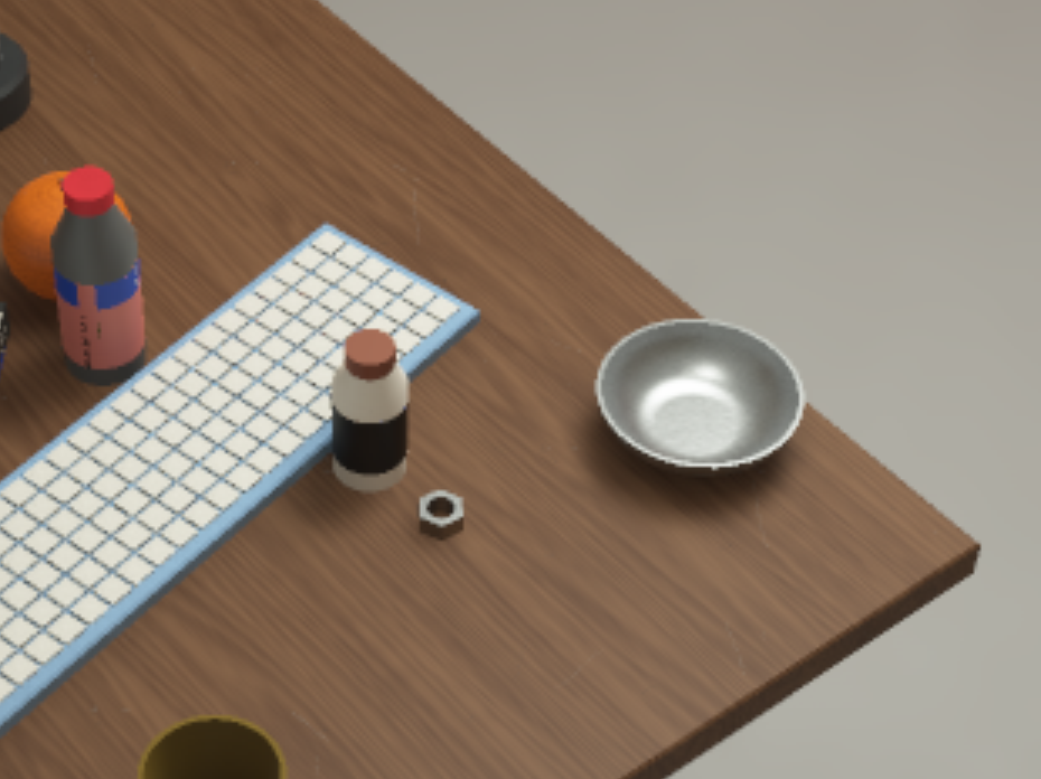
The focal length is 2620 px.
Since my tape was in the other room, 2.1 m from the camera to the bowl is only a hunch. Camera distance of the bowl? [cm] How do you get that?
Real size ~ 12.6 cm
Opposite edges: (599, 397), (804, 397)
Apparent size = 804 - 599 = 205 px
Distance = focal length * real size / apparent size = 2620 * 12.6 / 205 = 161.0 cm
